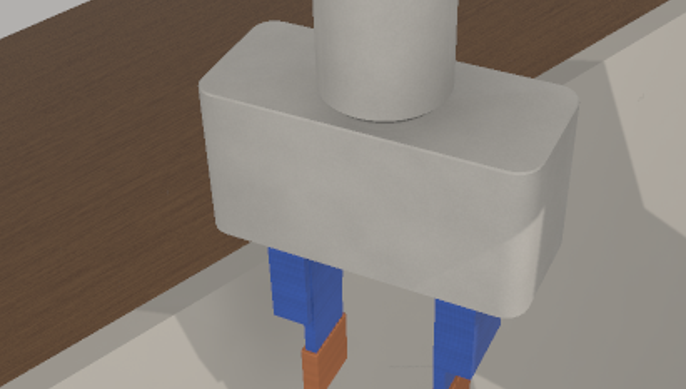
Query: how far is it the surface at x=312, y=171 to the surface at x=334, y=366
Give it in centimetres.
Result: 12.3 cm
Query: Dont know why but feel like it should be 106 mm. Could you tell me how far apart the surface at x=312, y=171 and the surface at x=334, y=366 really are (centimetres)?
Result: 12.3 cm
